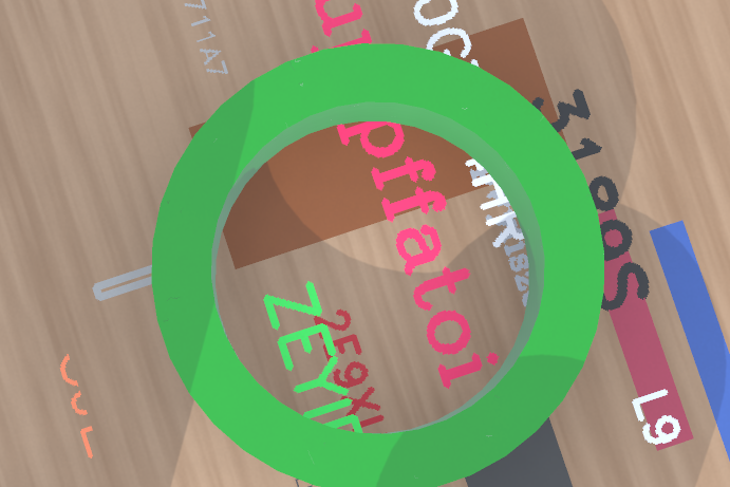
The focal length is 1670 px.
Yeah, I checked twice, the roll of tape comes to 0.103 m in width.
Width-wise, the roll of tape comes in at 0.103 m.
